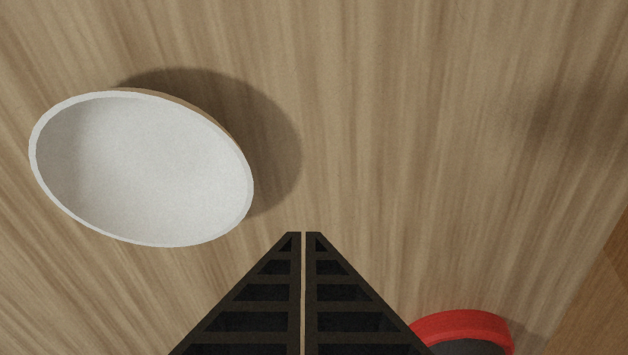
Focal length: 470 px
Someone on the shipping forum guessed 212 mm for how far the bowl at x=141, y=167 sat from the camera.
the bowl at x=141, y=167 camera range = 251 mm
